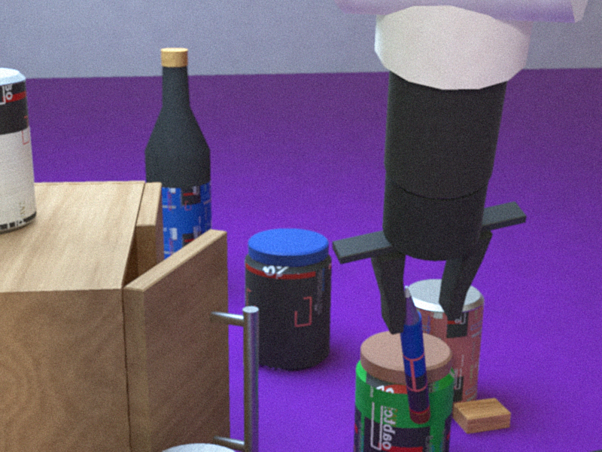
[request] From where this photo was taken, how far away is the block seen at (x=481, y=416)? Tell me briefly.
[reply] Roughly 76 cm from the viewpoint.
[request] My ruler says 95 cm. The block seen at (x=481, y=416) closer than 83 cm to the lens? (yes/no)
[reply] no
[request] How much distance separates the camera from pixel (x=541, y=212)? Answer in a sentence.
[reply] The camera is 179 cm from pixel (x=541, y=212).
